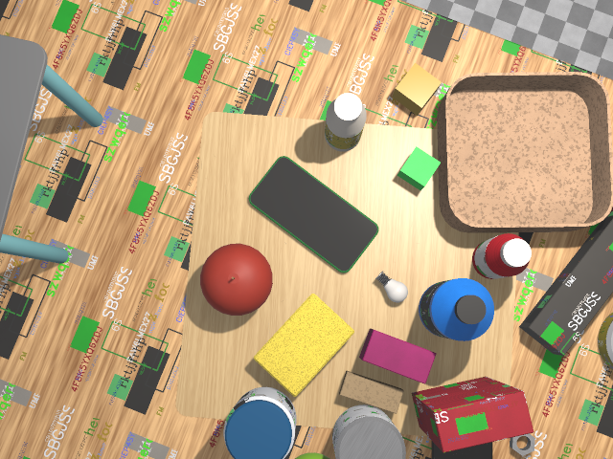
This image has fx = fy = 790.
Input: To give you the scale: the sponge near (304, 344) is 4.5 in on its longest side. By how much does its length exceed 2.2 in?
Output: 2.3 in
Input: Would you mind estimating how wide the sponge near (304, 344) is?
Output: 3 in
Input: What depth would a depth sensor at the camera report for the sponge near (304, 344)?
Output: 40.5 in
